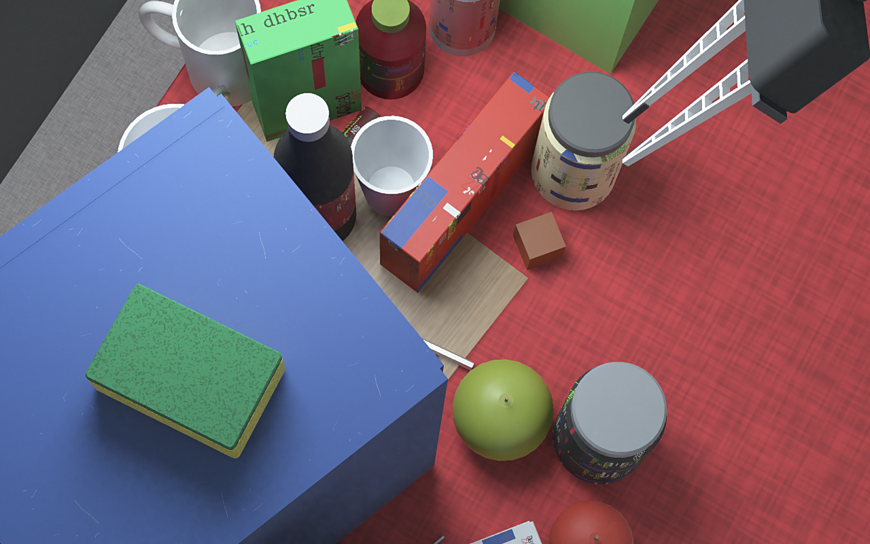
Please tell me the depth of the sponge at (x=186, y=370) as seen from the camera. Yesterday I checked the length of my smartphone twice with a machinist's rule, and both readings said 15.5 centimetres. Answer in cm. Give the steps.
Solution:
Real span ≈ 10.2 cm
Edge pixels: (109, 331), (264, 409)
Span in the image = sqrt((264 - 109)^2 + (409 - 331)^2) = 174 px
Focal length ≈ 1650 px
Depth = focal length * real span / span in the image = 1650 * 10.2 / 174 = 96.7 cm
